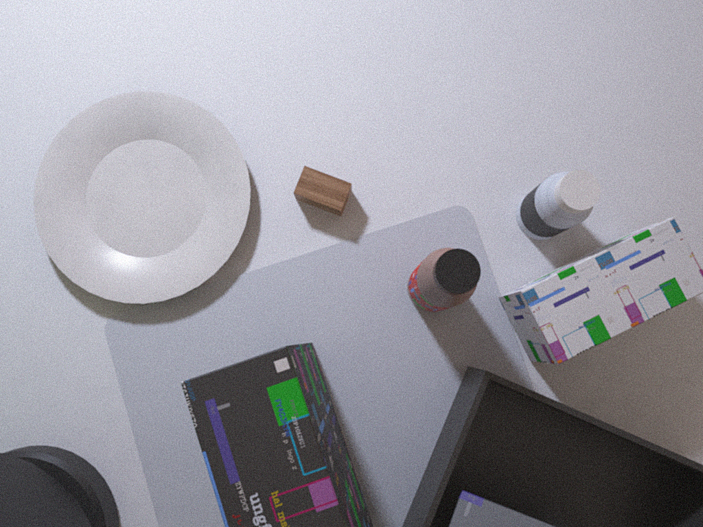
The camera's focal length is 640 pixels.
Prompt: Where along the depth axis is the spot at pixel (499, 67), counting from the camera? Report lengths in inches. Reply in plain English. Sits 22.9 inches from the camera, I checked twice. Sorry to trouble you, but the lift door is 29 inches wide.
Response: It's 22.9 inches away.

